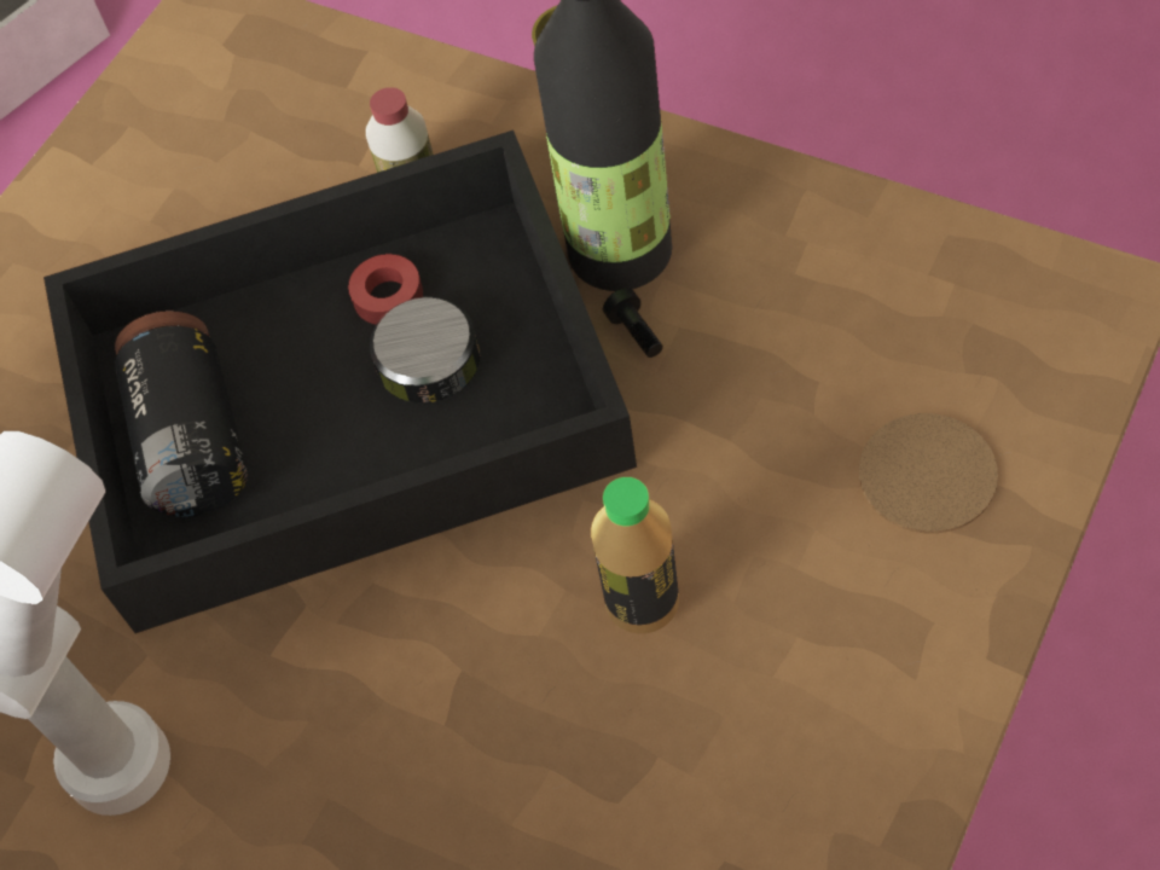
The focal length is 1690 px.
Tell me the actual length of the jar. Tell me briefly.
Along its longest axis, the jar measures 164 mm.
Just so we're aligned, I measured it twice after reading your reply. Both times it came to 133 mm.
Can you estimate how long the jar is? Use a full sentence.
The span of the jar along its longest direction is 133 mm.
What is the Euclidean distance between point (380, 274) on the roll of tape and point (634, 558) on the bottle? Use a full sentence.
A straight line from point (380, 274) on the roll of tape to point (634, 558) on the bottle would be 328 mm long.
